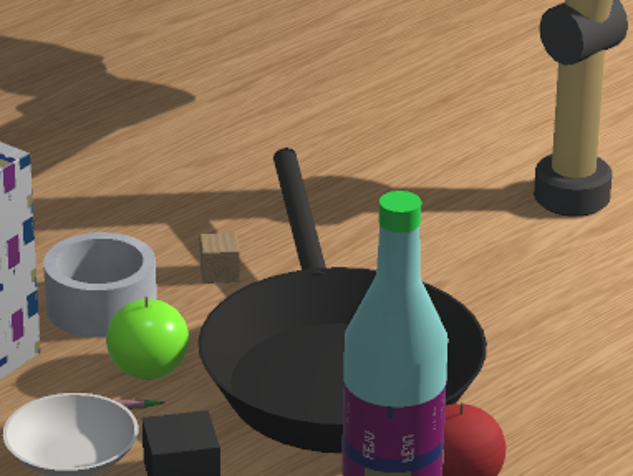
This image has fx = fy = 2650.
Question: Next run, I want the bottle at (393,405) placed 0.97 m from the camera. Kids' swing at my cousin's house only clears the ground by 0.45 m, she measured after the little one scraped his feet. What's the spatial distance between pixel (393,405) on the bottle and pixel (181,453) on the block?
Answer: 0.22 m

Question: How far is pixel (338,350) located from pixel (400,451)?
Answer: 0.32 m

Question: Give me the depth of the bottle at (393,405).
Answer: 1.93 m

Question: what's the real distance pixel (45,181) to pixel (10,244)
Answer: 0.34 m

